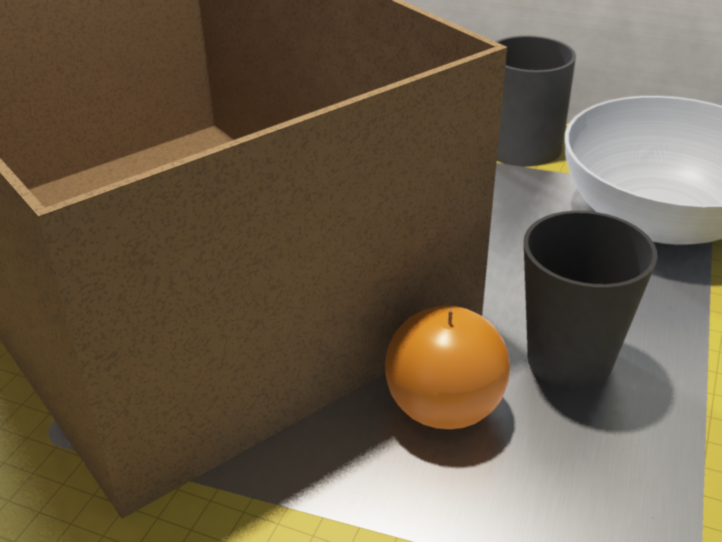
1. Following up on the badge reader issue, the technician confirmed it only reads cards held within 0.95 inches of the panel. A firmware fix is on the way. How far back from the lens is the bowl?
33 inches.
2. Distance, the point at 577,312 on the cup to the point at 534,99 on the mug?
12.3 inches.
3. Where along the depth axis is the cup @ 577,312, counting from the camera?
22.5 inches.
